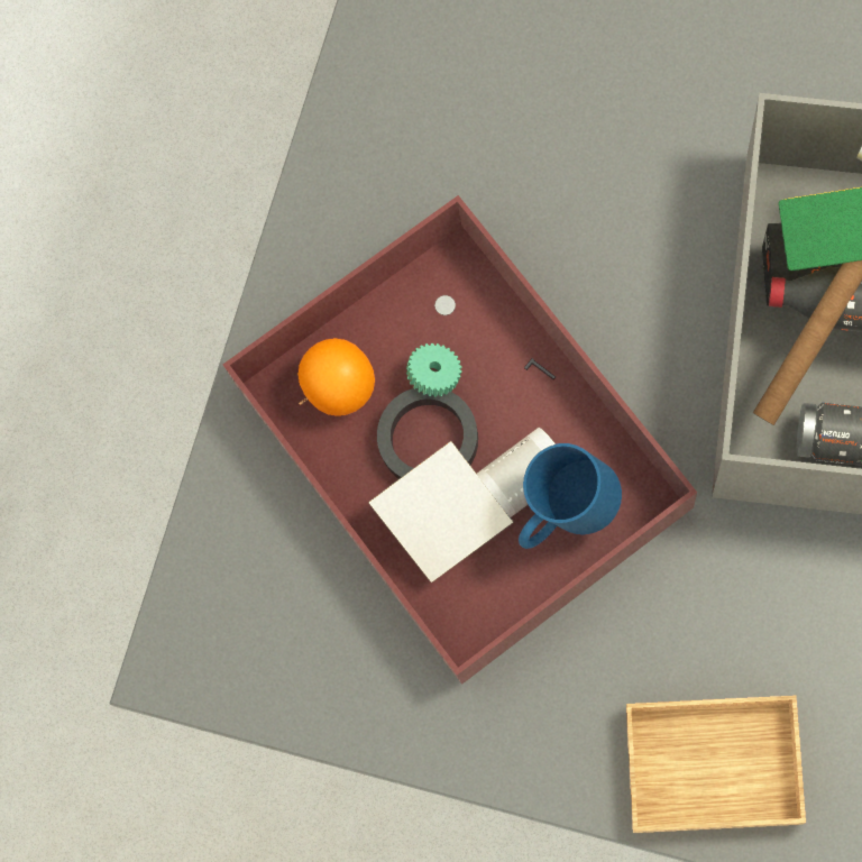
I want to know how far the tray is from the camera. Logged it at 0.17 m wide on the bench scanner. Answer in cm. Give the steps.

Physical size ≈ 17.0 cm (given)
Endpoints: (630, 768), (800, 759)
Apparent size = √((800 − 630)² + (768 − 759)²) = 170 px
Focal length ≈ 1970 px
Depth = focal length × physical size ÷ apparent size = 1970 × 17.0 ÷ 170 = 197.0 cm
